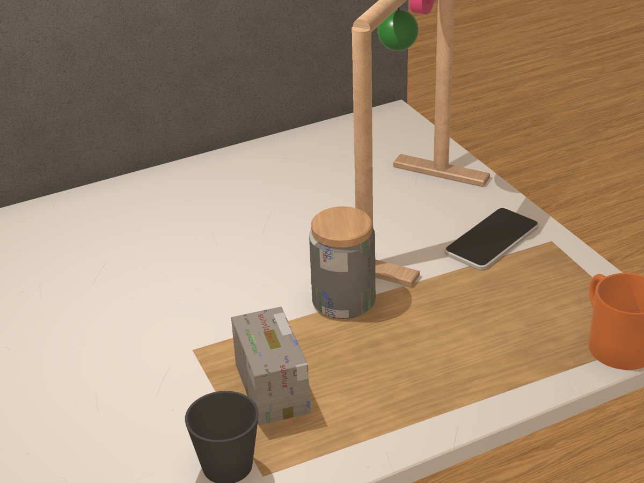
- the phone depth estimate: 1.67 m
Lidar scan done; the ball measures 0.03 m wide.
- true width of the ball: 0.03 m
